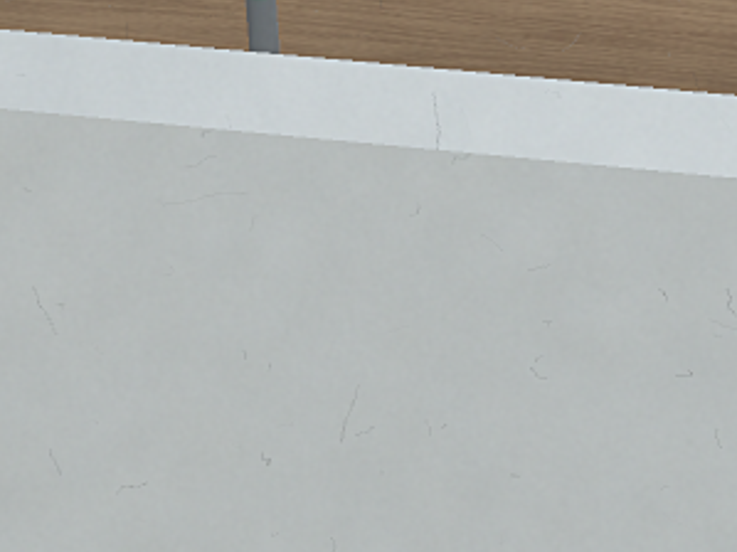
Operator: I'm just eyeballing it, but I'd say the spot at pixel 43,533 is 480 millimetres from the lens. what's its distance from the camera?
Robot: 495 millimetres
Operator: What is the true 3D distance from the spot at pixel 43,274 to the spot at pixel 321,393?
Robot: 53 millimetres
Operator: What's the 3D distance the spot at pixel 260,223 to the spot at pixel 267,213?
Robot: 3 millimetres
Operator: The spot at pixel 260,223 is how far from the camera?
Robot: 425 millimetres
